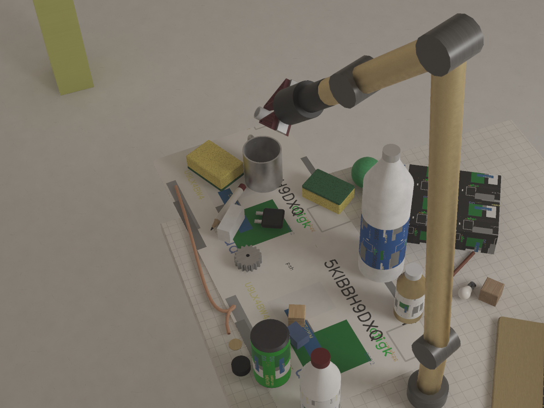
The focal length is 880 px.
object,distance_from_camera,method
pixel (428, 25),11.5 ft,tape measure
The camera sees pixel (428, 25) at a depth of 11.5 ft.
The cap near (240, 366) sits 5 ft from the camera.
